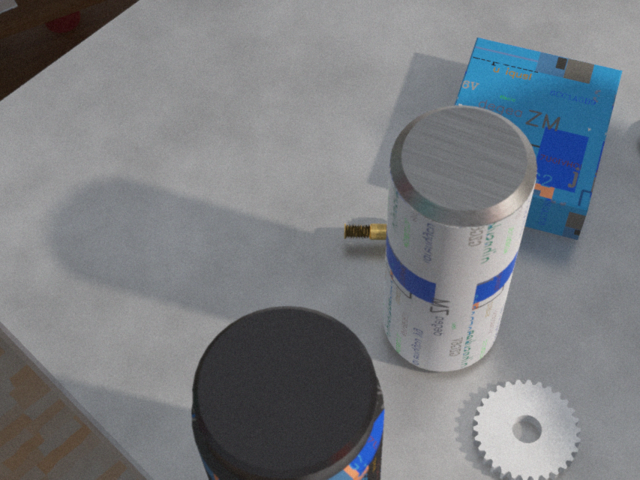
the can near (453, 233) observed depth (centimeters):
39.4
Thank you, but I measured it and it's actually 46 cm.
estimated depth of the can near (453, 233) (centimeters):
46
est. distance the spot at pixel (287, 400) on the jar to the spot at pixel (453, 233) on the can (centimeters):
10.4
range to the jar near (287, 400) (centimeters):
41.1
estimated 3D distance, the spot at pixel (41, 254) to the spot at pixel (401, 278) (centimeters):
22.5
